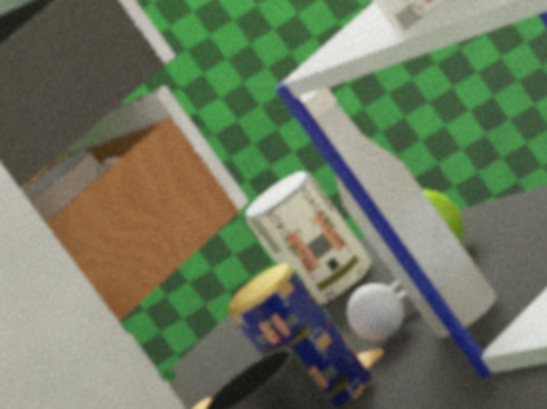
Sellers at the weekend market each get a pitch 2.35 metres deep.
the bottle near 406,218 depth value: 2.57 metres
